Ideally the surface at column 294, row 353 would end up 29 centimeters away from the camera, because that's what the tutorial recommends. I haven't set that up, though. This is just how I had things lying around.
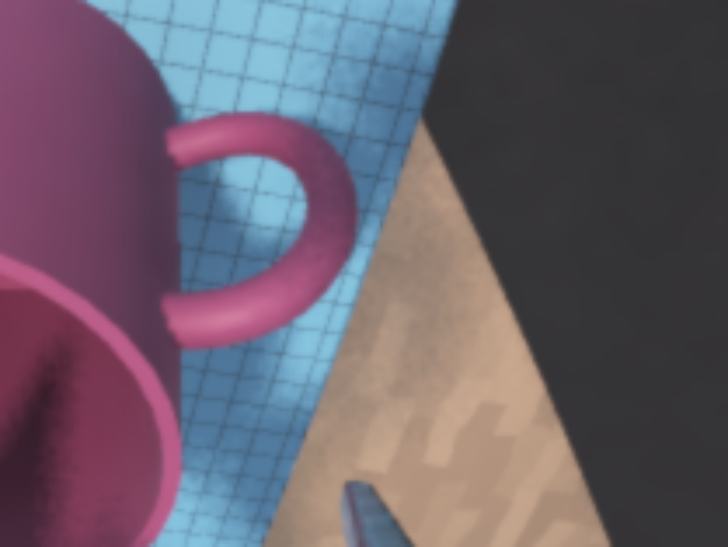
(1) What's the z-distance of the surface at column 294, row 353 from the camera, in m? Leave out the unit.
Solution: 0.294
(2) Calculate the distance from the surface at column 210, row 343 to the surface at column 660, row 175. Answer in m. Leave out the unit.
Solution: 0.533
